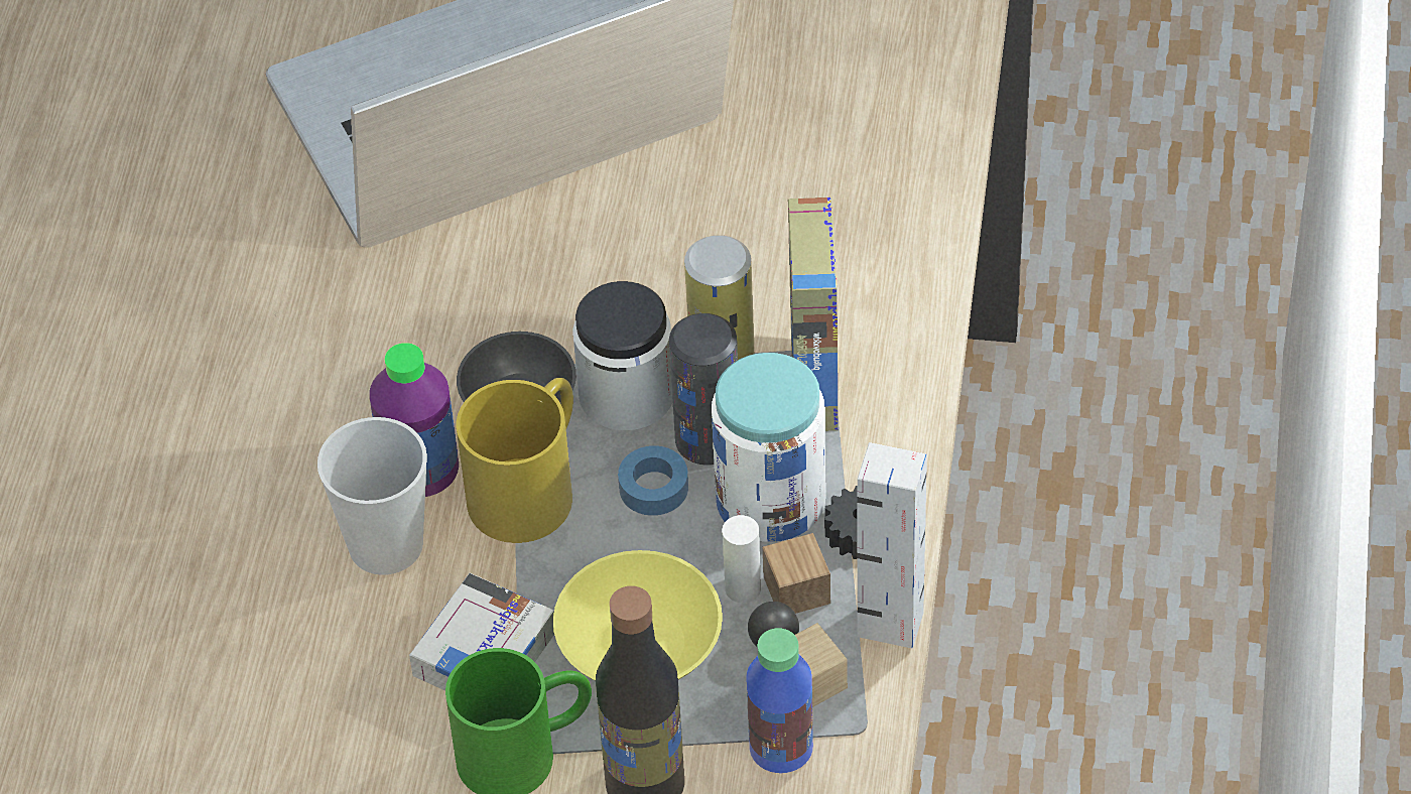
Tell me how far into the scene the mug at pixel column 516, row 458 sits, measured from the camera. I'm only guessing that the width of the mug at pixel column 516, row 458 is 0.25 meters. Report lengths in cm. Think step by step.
Real span ~ 8.4 cm
Edges: (461, 460), (568, 460)
Span in pixels = 568 - 461 = 107 px
Focal length ~ 3820 px
Distance from the camera = focal length * real span / span in pixels = 3820 * 8.4 / 107 = 299.9 cm
